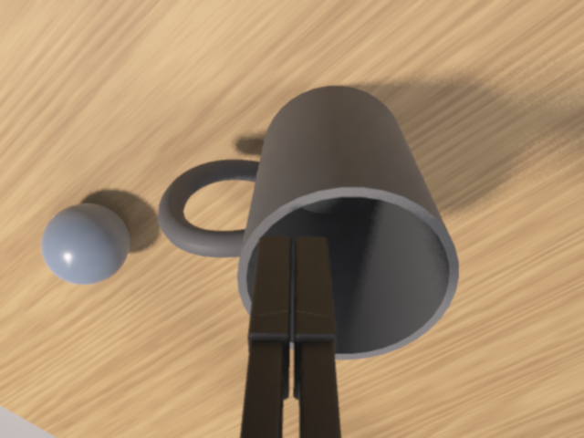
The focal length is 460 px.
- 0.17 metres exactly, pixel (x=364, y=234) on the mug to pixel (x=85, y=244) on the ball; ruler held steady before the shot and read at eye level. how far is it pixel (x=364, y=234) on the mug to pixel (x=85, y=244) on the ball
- 0.17 metres.
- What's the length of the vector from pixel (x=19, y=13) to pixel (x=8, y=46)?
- 0.021 metres.
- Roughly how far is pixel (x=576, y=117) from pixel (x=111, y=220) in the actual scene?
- 0.294 metres.
